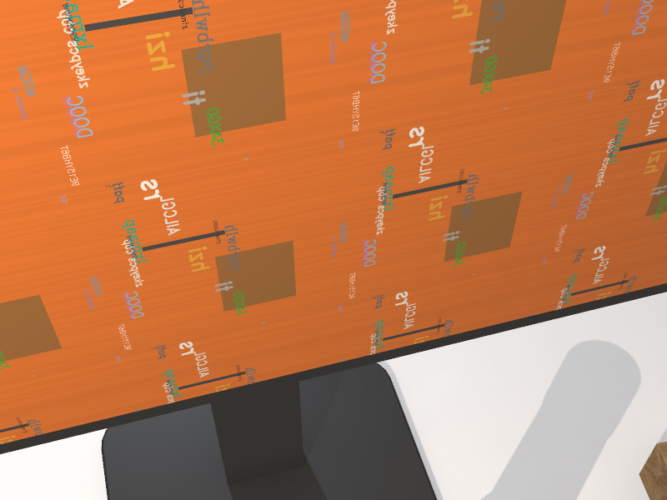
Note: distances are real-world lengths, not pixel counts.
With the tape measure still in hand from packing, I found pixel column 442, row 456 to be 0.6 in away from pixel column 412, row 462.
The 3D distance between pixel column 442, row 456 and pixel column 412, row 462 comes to 0.6 in.
